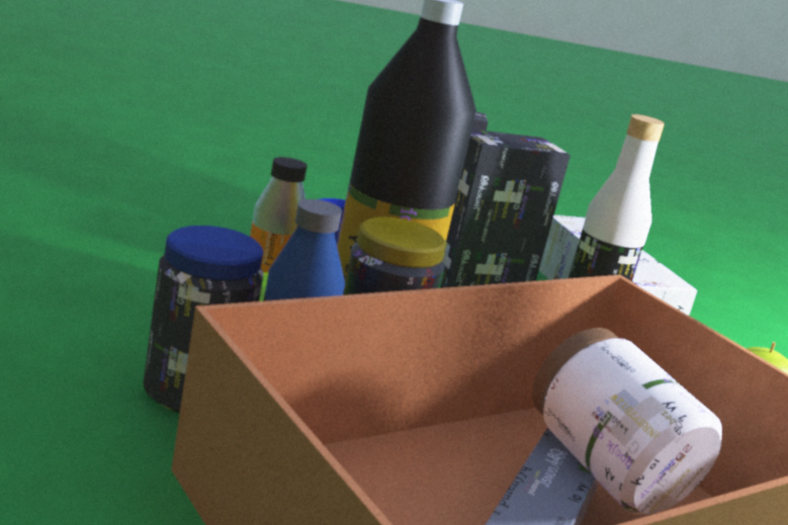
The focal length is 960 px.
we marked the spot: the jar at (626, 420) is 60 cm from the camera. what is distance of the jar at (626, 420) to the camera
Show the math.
Distance = 60.0 cm (from the question)
No estimate is needed, so the answer is 60.0 cm.
